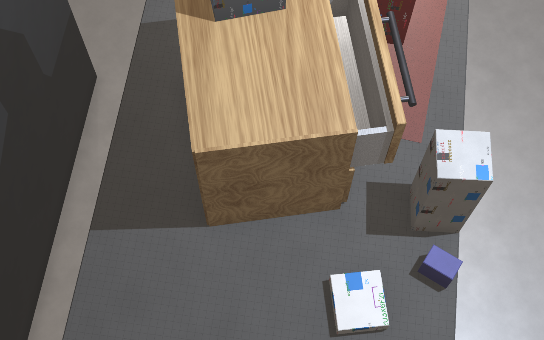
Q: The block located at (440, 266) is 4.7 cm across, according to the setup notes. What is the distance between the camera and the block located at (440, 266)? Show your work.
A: True size ≈ 4.7 cm (from the question)
Opposite edges: (425, 258), (455, 275)
Size in the image = √((455 - 425)² + (275 - 258)²) = 34 px
Focal length ≈ 780 px
Depth = focal length × true size / size in the image = 780 × 4.7 / 34 = 107.8 cm
